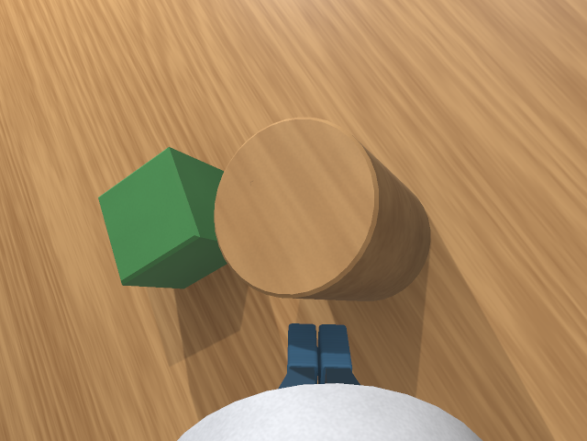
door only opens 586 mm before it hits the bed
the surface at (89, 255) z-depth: 283 mm.
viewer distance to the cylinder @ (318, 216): 138 mm.
